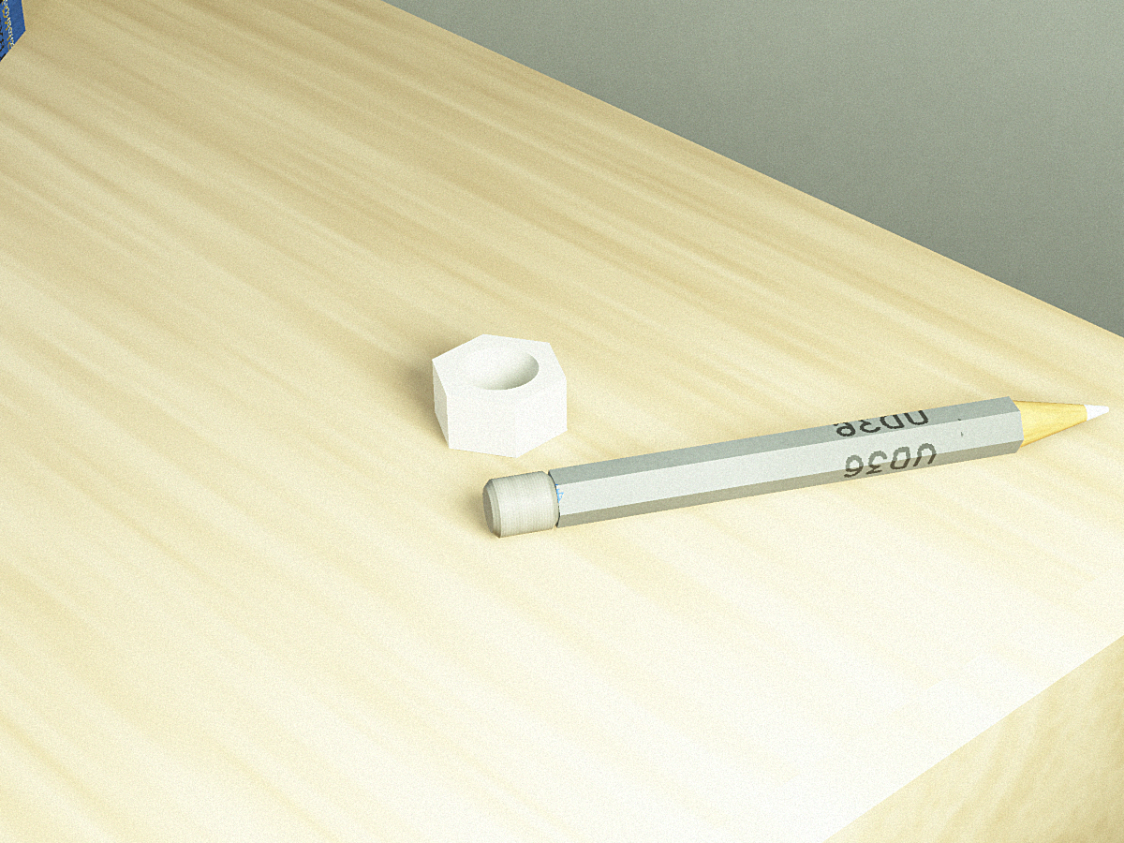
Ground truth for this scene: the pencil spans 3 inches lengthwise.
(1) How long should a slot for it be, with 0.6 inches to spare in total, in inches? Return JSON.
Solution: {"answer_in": 3.6}
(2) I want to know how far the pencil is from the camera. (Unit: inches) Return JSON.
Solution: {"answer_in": 11.4}
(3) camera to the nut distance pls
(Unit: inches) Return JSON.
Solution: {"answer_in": 11.7}
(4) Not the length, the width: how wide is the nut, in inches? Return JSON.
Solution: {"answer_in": 0.6}
